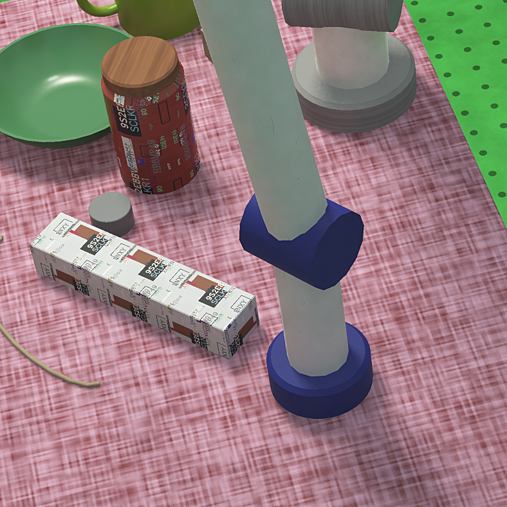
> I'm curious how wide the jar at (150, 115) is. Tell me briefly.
Probably around 0.2 ft.
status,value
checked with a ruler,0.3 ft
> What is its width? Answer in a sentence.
You said it's 0.3 ft.
